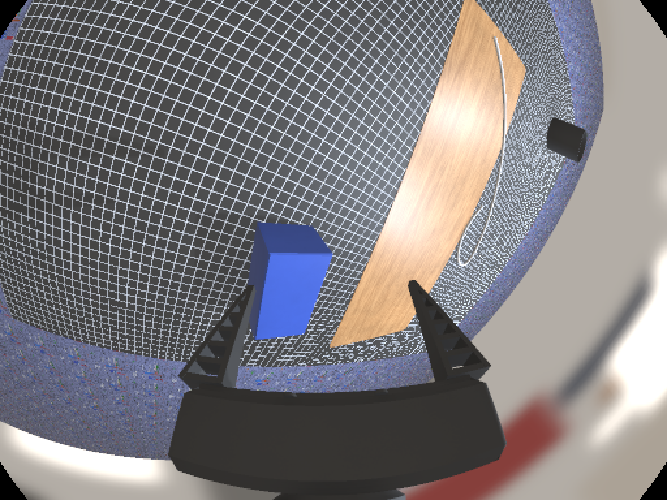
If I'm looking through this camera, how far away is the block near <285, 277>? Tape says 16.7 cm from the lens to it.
16.7 cm
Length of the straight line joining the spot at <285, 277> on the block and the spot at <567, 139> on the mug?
51.1 cm
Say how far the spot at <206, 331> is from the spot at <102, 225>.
14.5 cm
